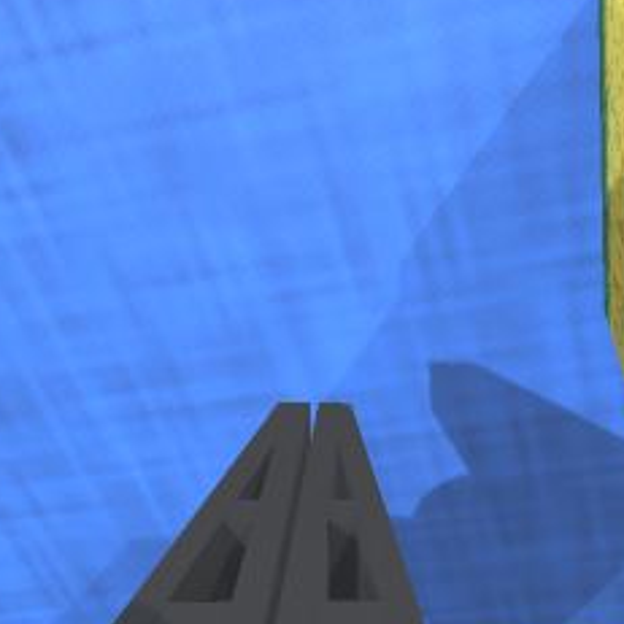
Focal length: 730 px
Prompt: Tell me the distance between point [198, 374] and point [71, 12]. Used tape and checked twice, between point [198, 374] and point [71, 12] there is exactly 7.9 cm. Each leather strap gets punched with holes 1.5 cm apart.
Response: 7.9 cm.

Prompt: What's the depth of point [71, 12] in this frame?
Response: 12.7 cm.

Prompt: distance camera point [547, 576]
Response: 18.6 cm.

